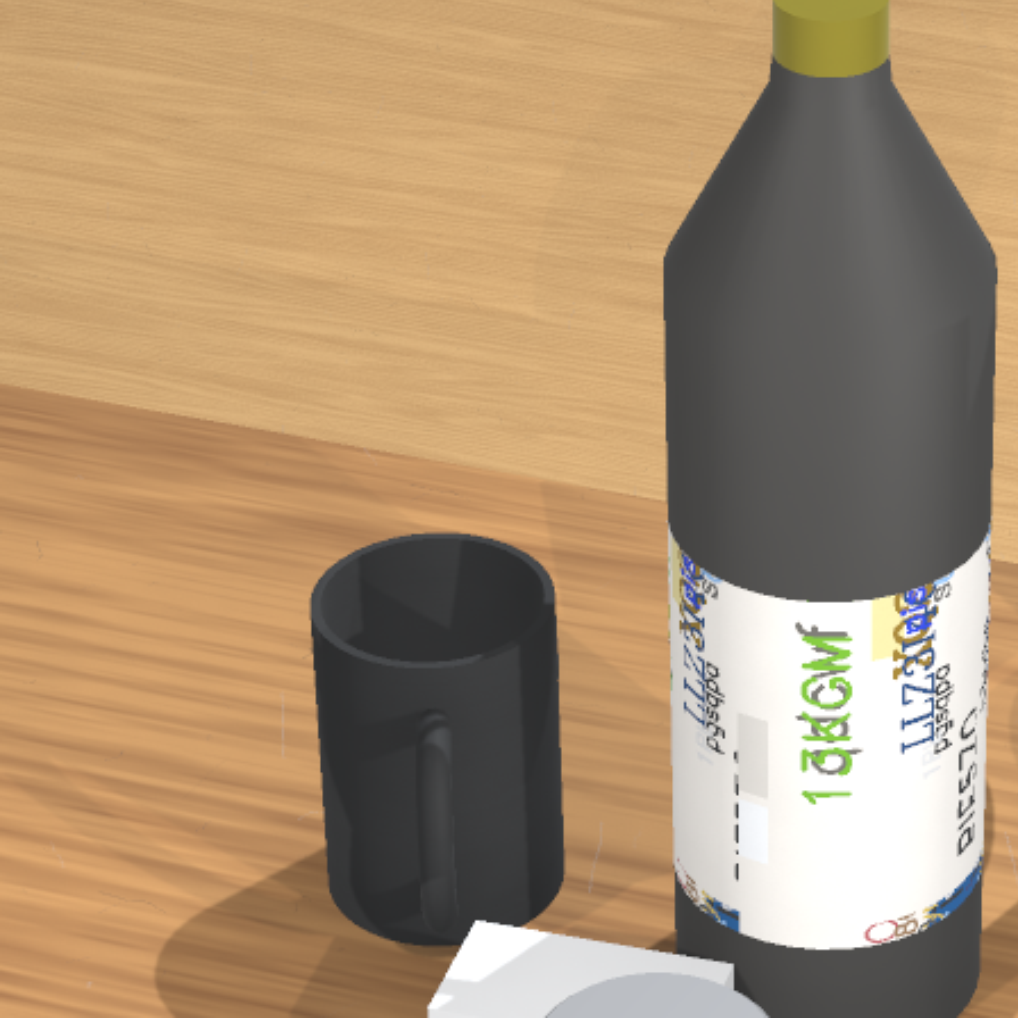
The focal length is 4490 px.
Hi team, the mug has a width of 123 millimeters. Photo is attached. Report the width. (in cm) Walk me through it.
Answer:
Actual span = 12.3 cm (your figure)
Answer: 12.3 cm
